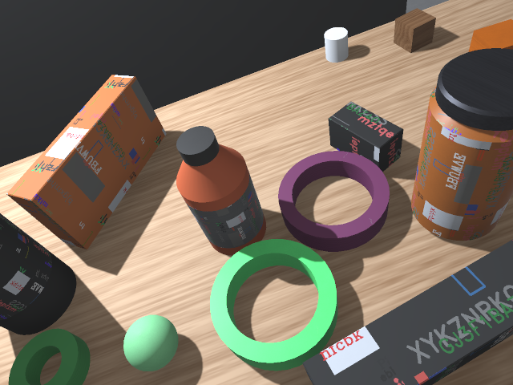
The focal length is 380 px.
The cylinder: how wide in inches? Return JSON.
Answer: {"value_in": 1.1}
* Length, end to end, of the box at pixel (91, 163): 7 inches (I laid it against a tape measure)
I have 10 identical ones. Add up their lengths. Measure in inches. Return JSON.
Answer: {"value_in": 70}
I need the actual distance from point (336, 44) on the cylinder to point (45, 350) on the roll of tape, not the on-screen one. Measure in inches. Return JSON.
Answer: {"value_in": 18.4}
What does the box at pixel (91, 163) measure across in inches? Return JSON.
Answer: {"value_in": 3.7}
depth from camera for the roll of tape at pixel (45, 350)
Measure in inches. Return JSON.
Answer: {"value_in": 13.2}
